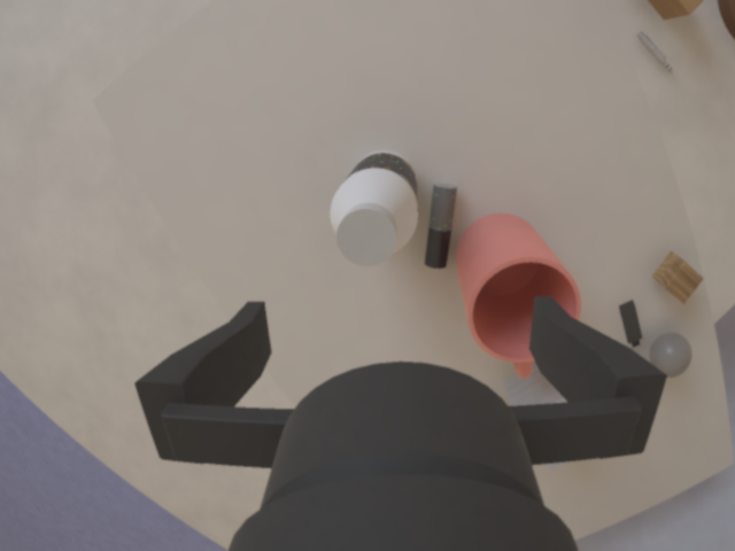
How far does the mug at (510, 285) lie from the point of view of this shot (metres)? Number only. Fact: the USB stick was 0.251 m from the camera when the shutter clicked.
0.392
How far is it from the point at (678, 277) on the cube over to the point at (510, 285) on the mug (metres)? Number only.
0.147
